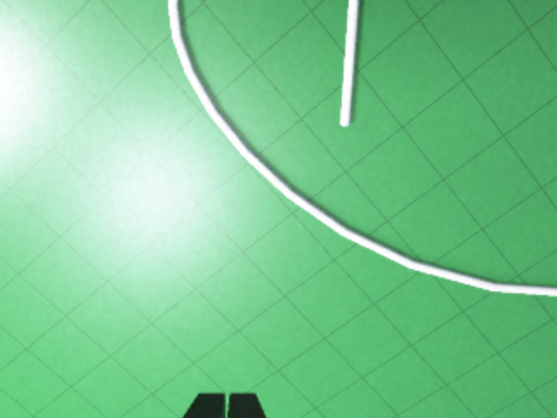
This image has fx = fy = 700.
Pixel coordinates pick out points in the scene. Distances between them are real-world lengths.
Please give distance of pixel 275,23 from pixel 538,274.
14.6 cm.
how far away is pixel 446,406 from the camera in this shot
31.5 cm.
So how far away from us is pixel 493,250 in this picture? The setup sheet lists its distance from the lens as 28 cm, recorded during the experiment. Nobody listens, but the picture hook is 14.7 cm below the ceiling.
28 cm.
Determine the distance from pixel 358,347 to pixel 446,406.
5.1 cm.
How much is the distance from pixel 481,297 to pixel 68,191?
17.2 cm.
